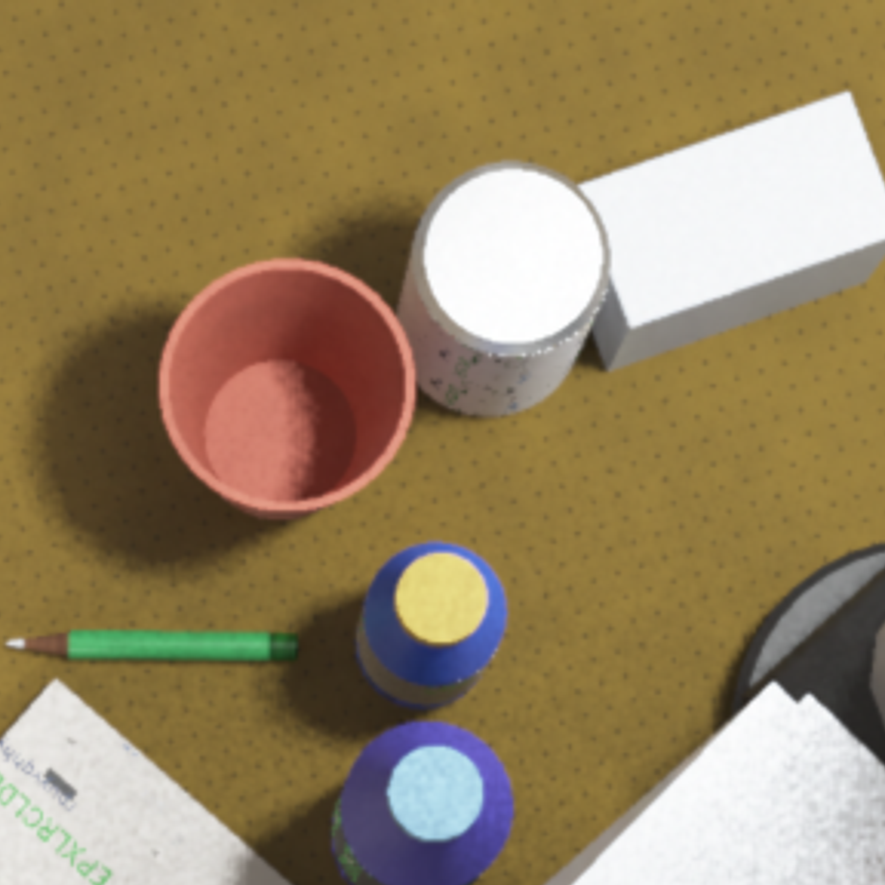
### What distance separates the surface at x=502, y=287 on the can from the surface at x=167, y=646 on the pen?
0.19 meters

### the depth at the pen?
1.57 meters

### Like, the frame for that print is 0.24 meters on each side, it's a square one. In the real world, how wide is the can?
0.06 meters

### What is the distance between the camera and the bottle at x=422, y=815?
1.42 meters

